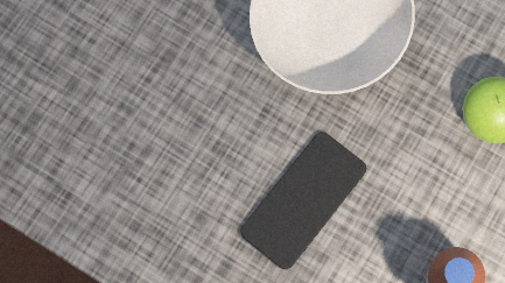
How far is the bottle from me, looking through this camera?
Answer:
106.4 cm
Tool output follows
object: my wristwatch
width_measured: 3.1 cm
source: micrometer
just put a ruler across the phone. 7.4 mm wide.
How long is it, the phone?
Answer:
15.3 cm
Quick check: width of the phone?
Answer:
7.4 mm can't be right. It looks like about 7.4 cm.
